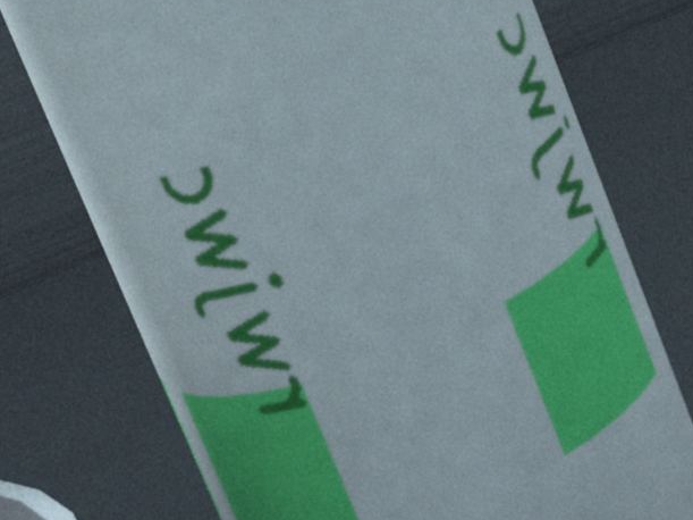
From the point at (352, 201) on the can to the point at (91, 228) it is 0.35 m.
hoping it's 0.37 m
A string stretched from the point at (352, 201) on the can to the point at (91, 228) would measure 0.35 m.
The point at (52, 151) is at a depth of 0.68 m.
